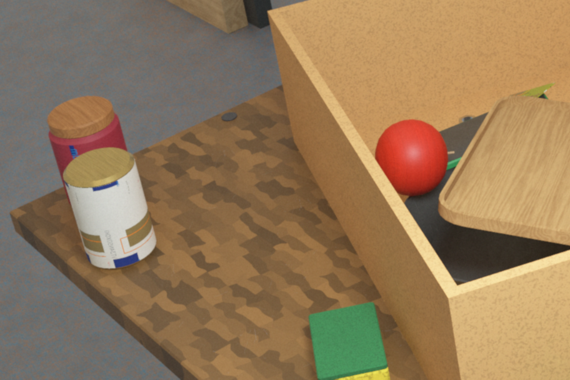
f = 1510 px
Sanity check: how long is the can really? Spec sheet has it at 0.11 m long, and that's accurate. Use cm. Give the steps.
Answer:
Real size ≈ 11.0 cm (from the question)
There's nothing to calculate: the length is 11.0 cm.
